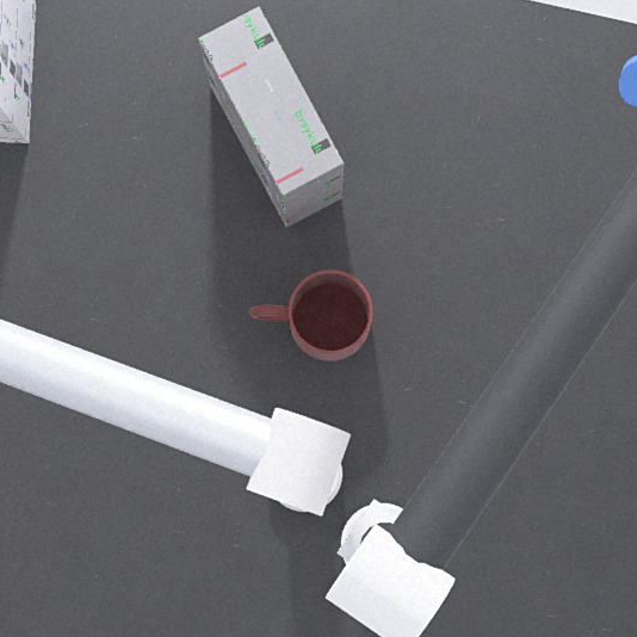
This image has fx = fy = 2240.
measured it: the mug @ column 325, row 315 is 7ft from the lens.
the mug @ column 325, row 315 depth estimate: 7ft
